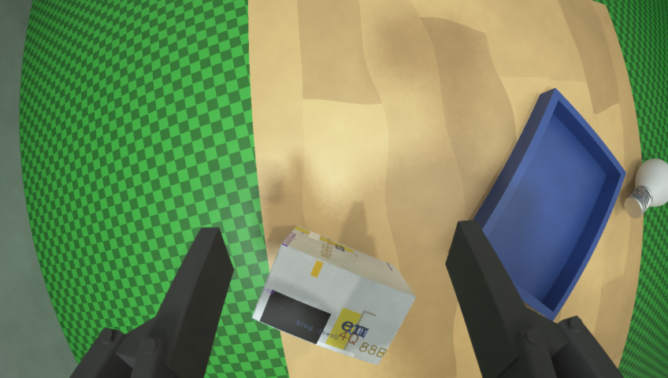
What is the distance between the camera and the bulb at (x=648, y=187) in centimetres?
18.3 centimetres

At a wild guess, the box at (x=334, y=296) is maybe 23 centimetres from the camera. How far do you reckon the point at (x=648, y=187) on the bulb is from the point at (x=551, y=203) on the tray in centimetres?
13 centimetres

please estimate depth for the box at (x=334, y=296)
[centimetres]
15.6 centimetres

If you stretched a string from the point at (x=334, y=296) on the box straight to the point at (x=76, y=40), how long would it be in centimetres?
37.3 centimetres

